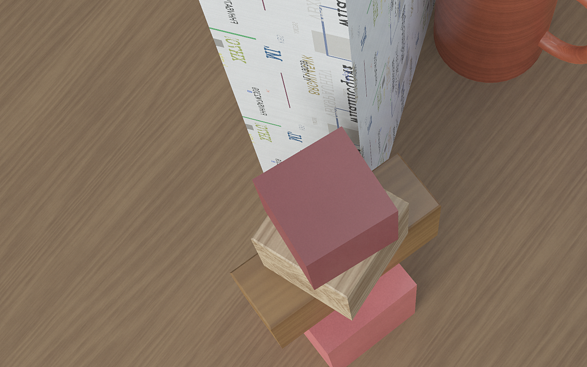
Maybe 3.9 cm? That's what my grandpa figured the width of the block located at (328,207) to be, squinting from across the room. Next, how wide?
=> 4.2 cm.
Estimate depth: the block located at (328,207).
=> 38.6 cm.
